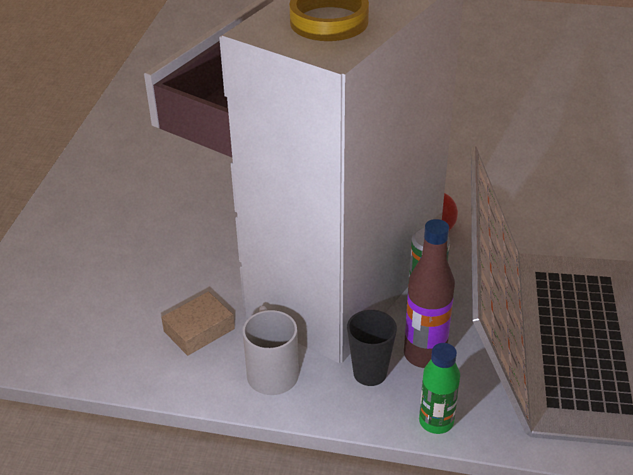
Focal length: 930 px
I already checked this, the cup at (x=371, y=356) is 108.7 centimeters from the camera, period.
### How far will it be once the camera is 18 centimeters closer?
That would be 90.7 centimeters.

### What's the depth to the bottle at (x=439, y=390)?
Depth: 102.7 centimeters.

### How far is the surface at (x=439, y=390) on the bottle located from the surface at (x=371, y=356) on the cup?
It comes to 9.9 centimeters.

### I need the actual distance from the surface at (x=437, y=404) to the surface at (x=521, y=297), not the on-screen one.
25.3 centimeters

